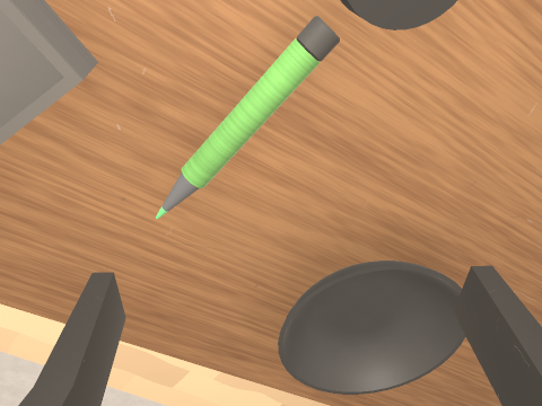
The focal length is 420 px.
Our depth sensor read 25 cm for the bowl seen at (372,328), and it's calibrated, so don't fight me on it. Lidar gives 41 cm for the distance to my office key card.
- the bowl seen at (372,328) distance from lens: 25 cm
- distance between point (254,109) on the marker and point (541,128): 13 cm
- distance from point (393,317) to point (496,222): 8 cm
